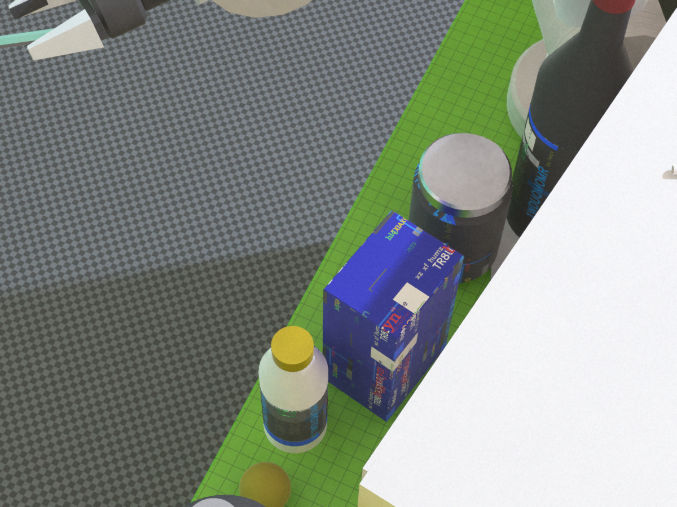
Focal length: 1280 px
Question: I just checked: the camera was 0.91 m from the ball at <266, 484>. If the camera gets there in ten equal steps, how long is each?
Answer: 0.091 m

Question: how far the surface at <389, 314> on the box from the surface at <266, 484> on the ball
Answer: 0.16 m

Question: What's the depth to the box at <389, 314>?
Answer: 0.857 m

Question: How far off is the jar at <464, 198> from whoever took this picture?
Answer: 0.938 m

